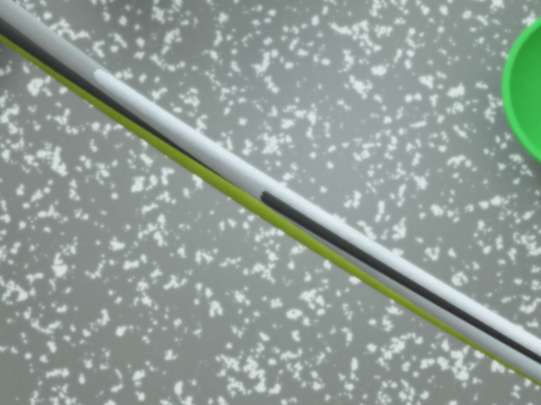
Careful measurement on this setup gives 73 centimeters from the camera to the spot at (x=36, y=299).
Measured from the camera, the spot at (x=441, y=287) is 45.1 centimeters away.
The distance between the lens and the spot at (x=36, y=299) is 73 centimeters.
